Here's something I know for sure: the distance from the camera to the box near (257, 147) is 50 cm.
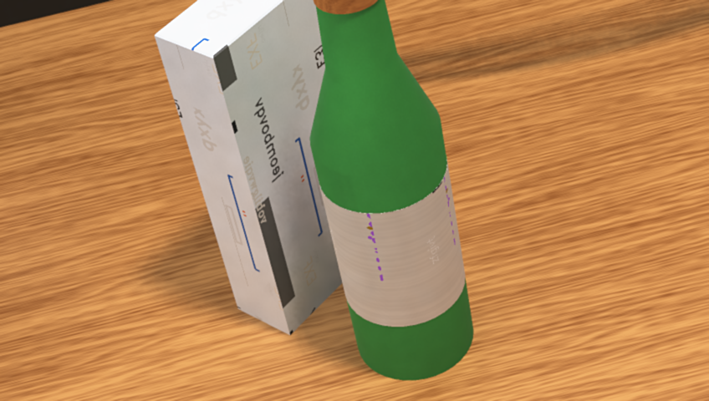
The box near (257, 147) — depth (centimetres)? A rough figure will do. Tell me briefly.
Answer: Measured from the camera, the box near (257, 147) is 50 cm away.
